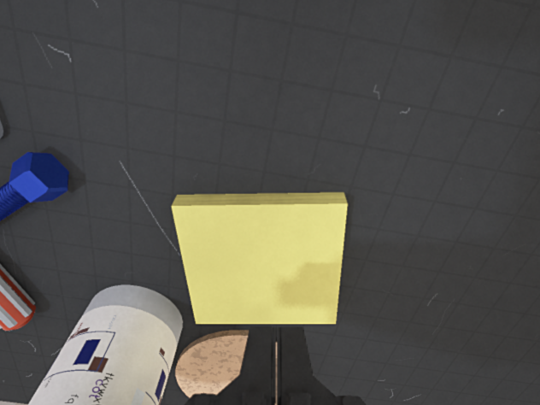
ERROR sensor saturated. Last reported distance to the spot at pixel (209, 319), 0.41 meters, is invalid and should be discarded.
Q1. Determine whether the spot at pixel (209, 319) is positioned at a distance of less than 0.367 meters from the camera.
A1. Yep

